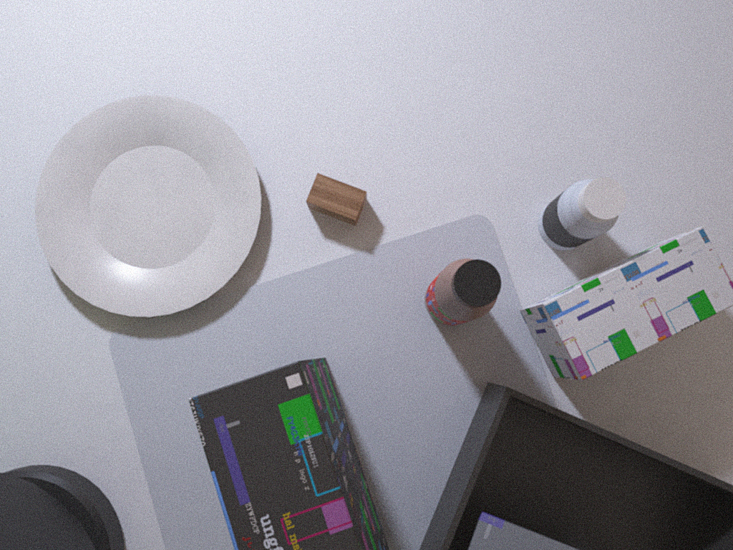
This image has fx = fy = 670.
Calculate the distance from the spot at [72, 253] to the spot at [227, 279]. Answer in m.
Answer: 0.131
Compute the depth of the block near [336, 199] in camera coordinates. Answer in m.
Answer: 0.543
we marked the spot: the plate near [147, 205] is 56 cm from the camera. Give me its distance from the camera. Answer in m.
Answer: 0.56
